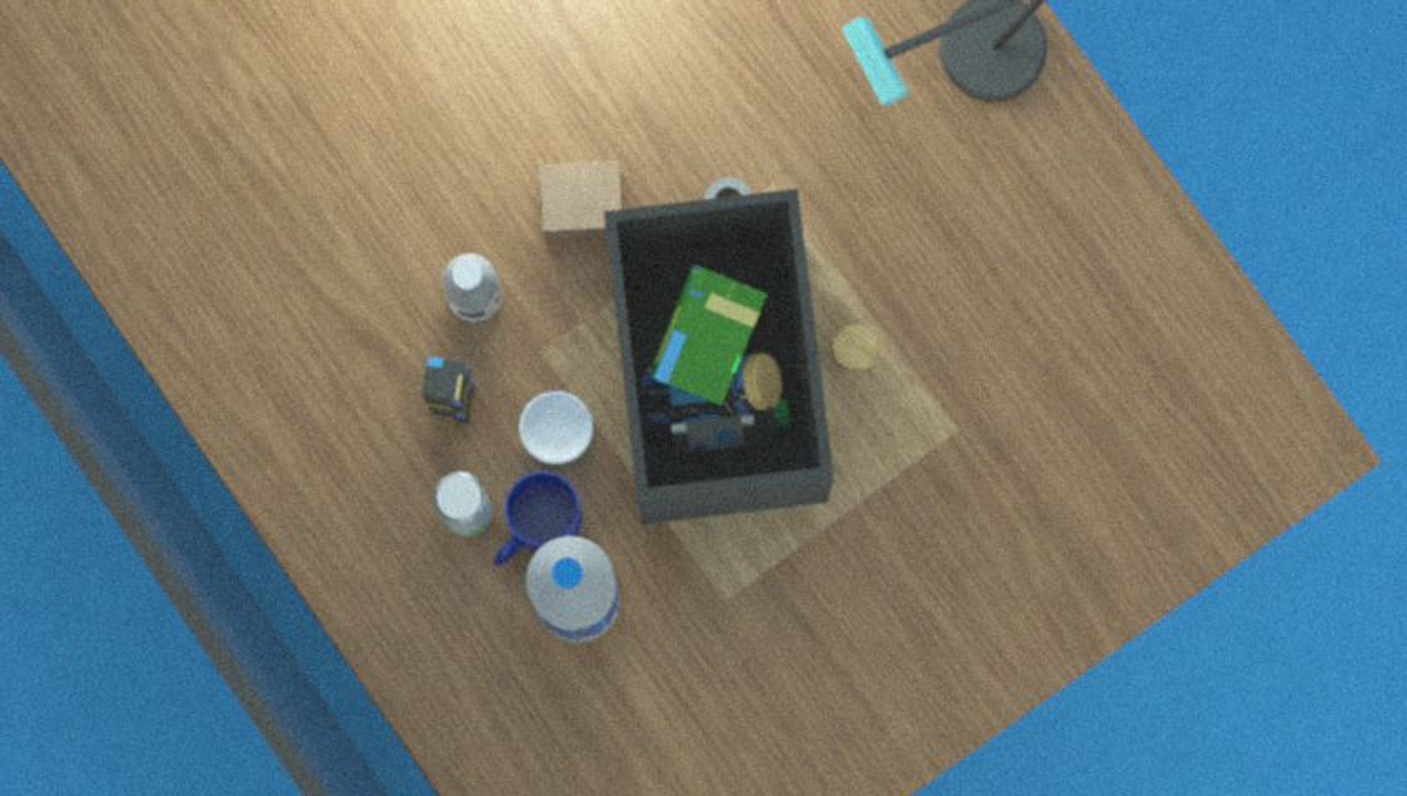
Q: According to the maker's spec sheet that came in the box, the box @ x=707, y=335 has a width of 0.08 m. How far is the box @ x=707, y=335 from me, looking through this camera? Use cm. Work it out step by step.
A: True size = 8.0 cm (your figure)
Opposite edges: (670, 320), (742, 349)
Size in pixels = √((742 - 670)² + (349 - 320)²) = 78 px
Focal length ≈ 3960 px
Depth = focal length · true size / size in pixels = 3960 · 8.0 / 78 = 406.2 cm
